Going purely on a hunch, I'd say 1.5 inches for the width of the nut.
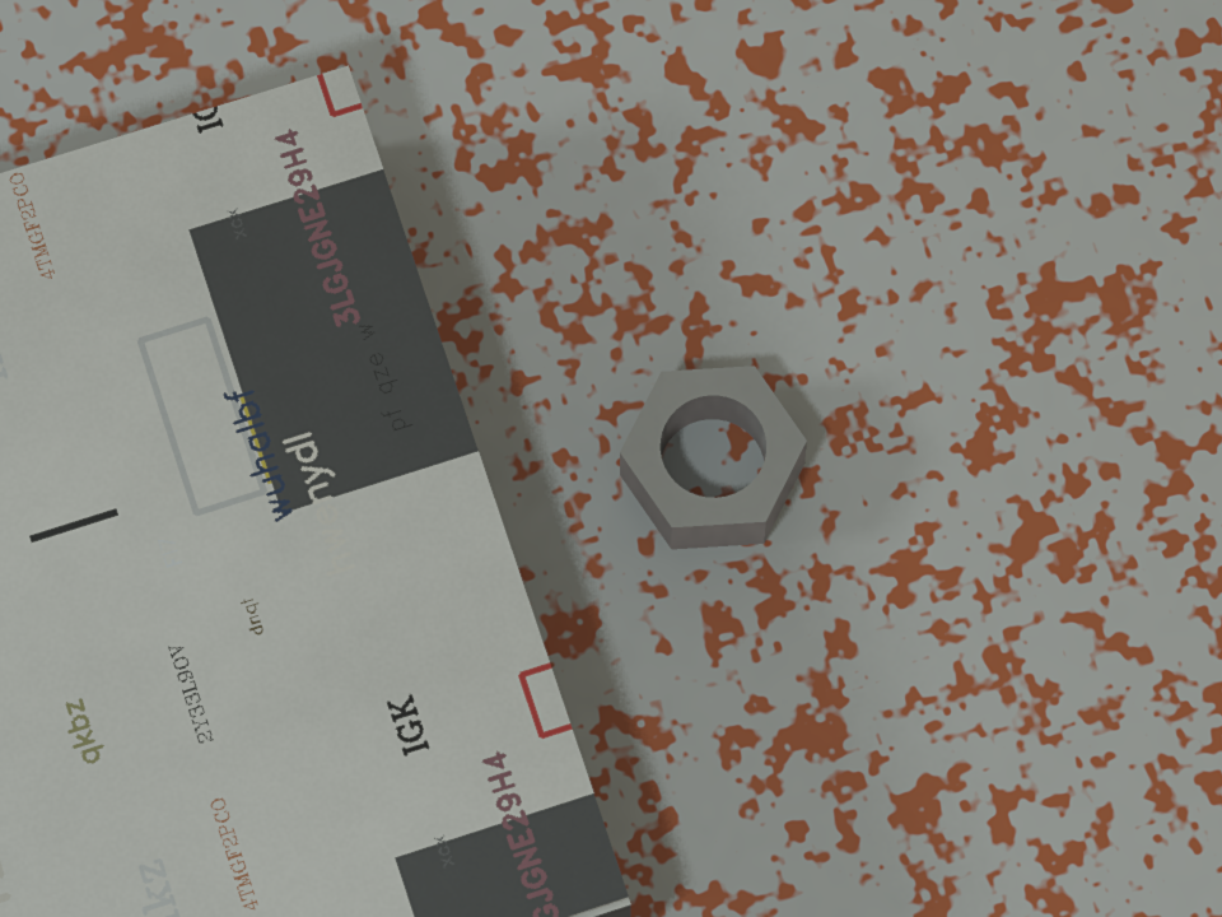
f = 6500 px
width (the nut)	1.1 inches
